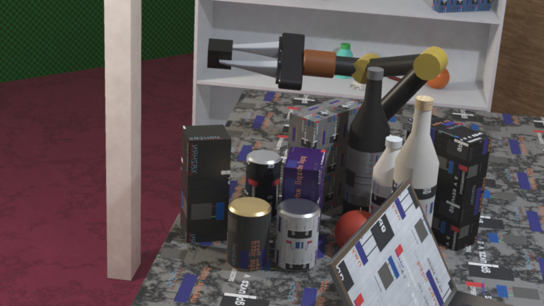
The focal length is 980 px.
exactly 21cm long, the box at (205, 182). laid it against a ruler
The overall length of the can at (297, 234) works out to 13cm.
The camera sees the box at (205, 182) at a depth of 172cm.
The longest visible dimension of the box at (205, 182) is 21cm.
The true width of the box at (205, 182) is 9cm.
